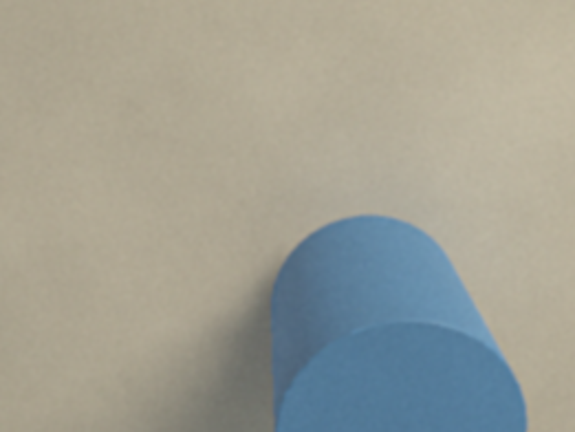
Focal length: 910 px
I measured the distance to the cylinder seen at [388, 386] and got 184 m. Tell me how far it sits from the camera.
That 184 m doesn't fit this picture. I'd estimate 184 millimeters.
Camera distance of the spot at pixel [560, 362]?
261 millimeters
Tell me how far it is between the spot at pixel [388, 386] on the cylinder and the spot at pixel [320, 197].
73 millimeters
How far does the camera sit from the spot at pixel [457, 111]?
238 millimeters
